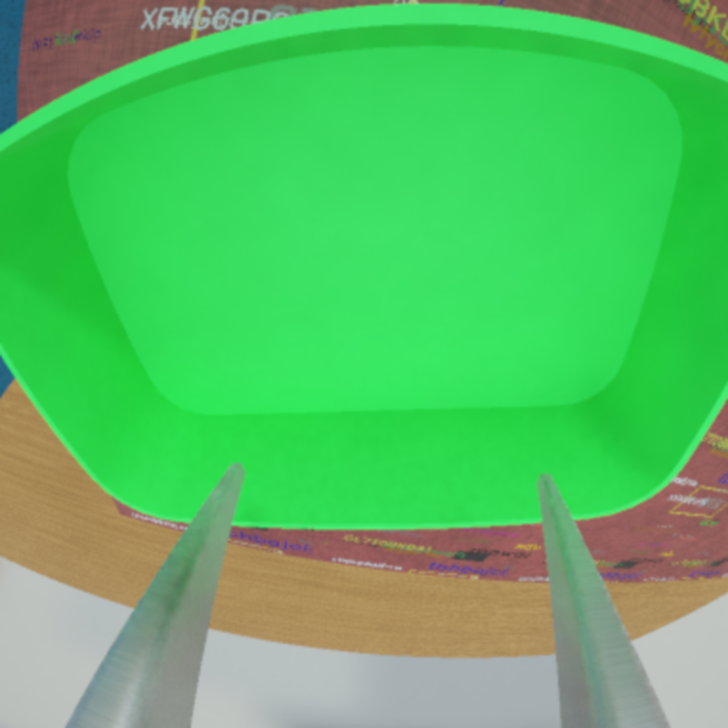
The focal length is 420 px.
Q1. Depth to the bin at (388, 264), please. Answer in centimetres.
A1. approx. 20.1 cm

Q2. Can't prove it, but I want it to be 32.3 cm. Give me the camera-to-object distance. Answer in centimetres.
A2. approx. 20.1 cm

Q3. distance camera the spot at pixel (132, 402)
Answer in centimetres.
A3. approx. 24.2 cm

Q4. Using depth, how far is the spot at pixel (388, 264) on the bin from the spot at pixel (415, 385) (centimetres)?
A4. approx. 8.1 cm

